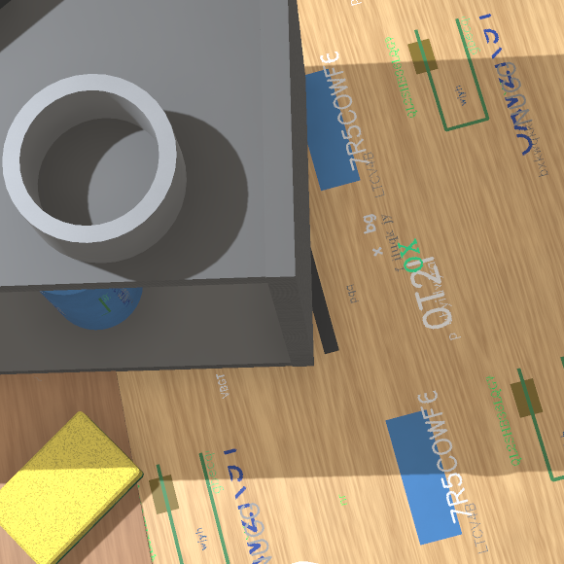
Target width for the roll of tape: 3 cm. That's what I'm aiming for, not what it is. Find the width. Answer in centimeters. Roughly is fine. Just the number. 9
